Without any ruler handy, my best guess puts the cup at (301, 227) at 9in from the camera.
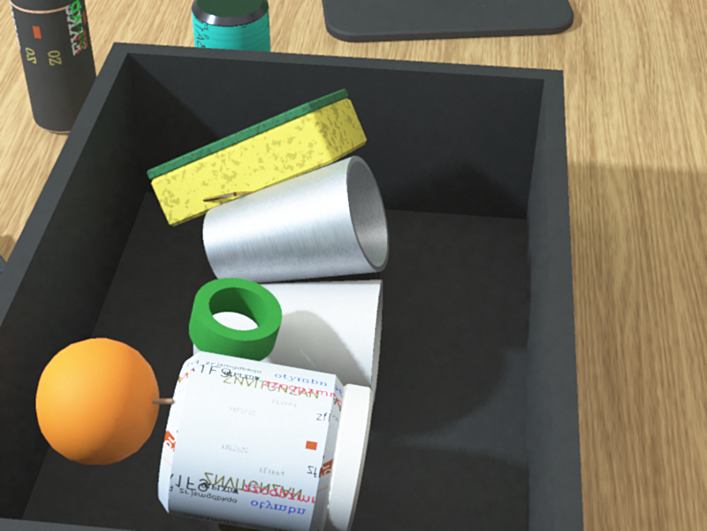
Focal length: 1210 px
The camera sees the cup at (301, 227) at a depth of 26.4in.
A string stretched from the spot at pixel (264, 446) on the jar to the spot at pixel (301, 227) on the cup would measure 5.8in.
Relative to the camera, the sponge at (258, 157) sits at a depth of 27.8in.
